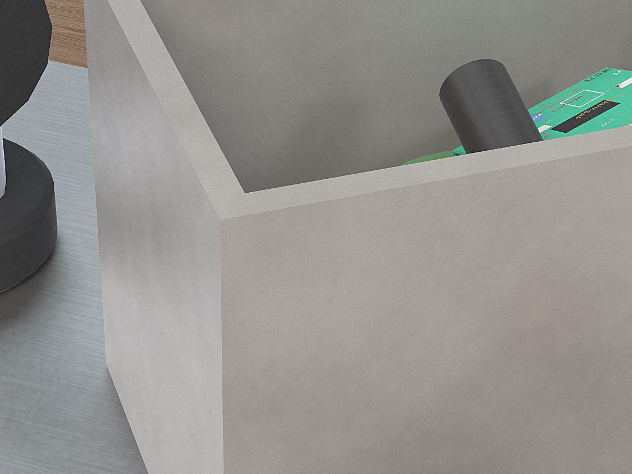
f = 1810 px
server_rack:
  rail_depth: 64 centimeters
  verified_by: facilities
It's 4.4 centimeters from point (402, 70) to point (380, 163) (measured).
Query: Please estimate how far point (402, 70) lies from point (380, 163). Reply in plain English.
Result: 4.4 centimeters
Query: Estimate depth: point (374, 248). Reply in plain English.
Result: 54.6 centimeters.
